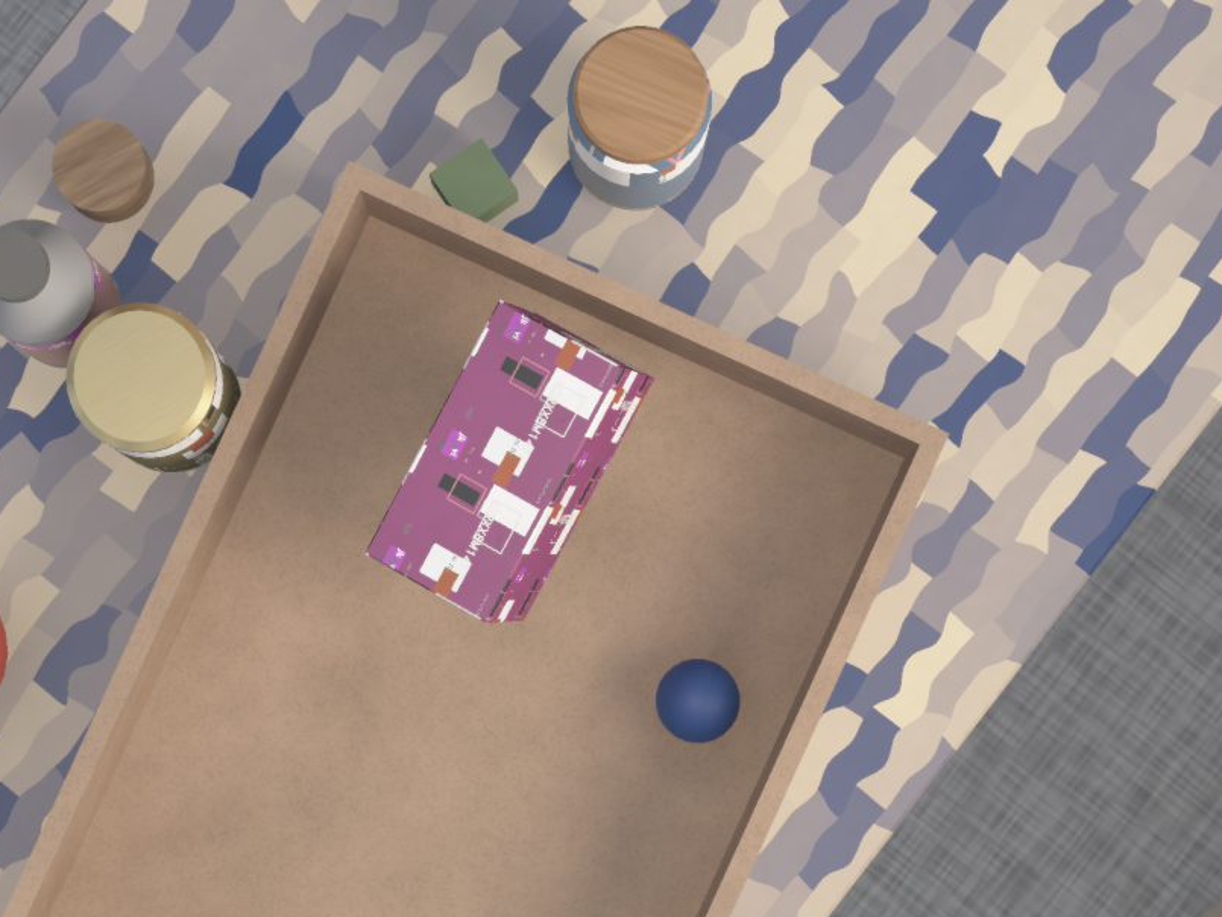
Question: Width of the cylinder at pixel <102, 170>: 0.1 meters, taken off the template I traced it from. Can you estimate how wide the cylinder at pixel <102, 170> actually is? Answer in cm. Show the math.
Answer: True size = 10.0 cm (as stated)
There's nothing to calculate: the width is 10.0 cm.
